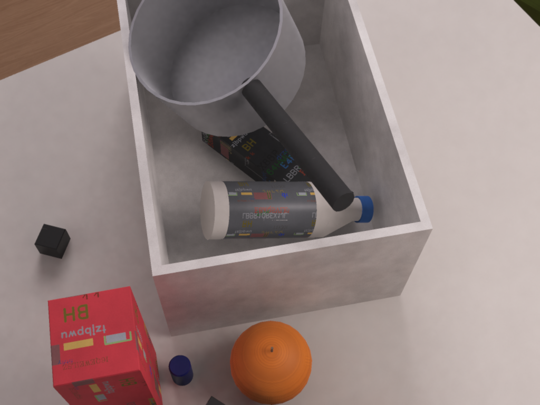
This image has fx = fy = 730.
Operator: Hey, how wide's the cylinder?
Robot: 2.1 cm
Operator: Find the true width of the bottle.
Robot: 5.9 cm
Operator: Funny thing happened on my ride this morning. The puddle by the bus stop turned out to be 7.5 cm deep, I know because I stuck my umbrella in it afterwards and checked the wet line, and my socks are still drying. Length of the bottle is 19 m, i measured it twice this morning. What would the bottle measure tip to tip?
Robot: Roughly 19 cm. The 19 m figure must have the wrong number or unit.
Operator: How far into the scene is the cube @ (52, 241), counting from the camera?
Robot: 82.3 cm
